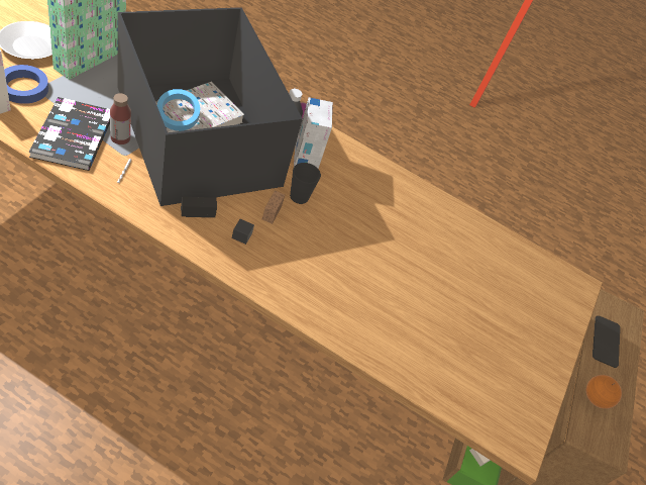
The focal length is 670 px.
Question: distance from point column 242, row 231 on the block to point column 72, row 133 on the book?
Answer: That's roughly 1.5 ft.

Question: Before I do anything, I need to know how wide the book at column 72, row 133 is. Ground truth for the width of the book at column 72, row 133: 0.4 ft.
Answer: 0.4 ft wide.

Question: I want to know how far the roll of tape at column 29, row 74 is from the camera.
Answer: The depth is 4.9 ft.

